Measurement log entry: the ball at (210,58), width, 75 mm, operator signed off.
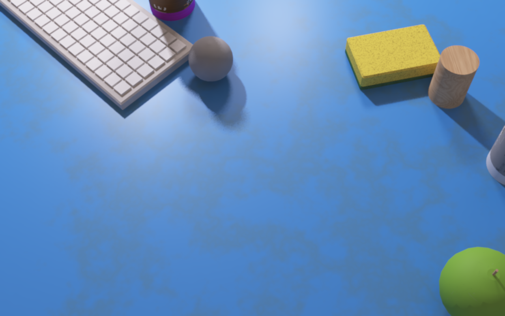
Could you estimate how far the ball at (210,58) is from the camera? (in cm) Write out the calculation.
Real size ≈ 7.5 cm (as stated)
Endpoints: (188, 58), (232, 58)
Size in the image = 232 − 188 = 44 px
Focal length ≈ 600 px
Distance = focal length × real size / size in the image = 600 × 7.5 / 44 = 102.3 cm
